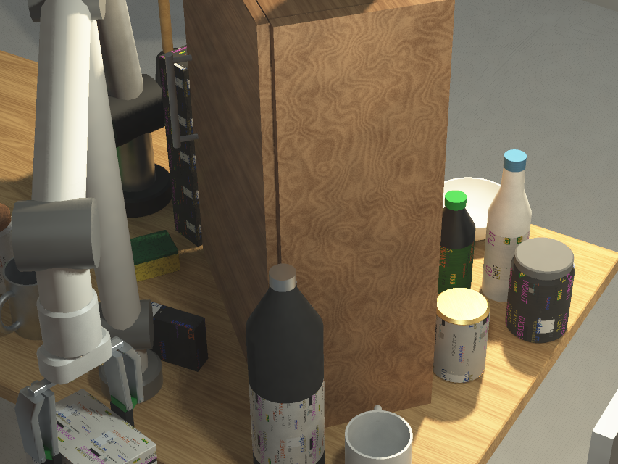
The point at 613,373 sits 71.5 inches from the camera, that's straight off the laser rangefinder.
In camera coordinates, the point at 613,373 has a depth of 71.5 inches.
